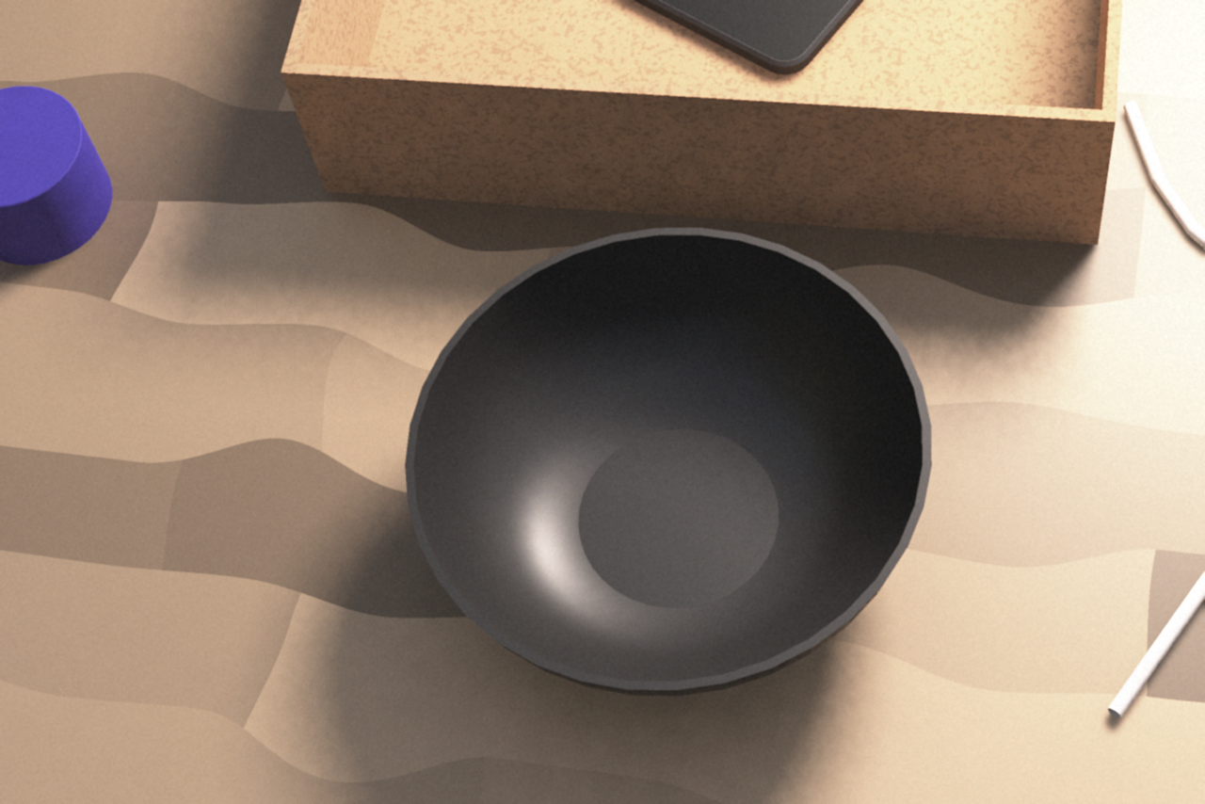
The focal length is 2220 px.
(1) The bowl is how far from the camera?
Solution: 80cm
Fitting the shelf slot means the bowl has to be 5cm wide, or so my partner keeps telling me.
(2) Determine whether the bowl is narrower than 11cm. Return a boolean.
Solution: false
